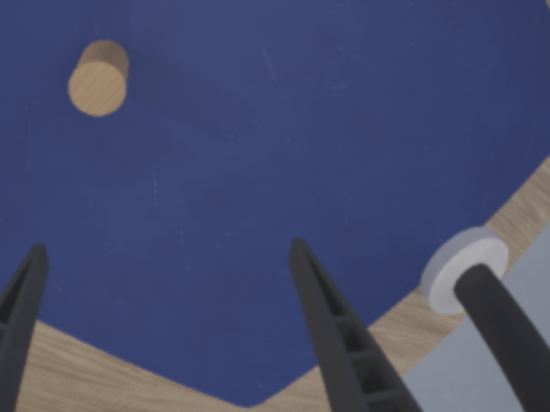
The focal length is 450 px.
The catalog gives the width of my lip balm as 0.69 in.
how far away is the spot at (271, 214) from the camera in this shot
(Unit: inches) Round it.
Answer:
12 in
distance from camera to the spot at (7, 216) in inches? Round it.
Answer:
10 in
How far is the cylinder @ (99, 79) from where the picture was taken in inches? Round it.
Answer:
7 in
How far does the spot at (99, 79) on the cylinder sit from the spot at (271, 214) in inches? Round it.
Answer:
6 in
